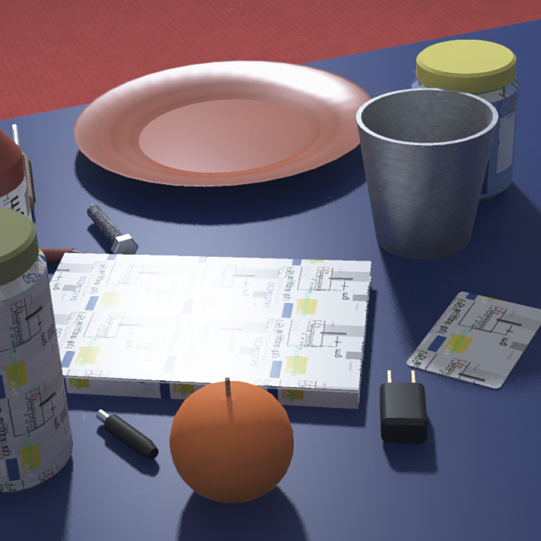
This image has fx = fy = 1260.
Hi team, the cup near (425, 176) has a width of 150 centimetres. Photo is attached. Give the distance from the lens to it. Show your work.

150 centimetres can't be right, so I'll go by the picture.
True size ~ 7.3 cm
Edge pixels: (365, 173), (485, 173)
Size in the image = 485 - 365 = 120 px
Distance = focal length * true size / size in the image = 1260 * 7.3 / 120 = 76.7 cm
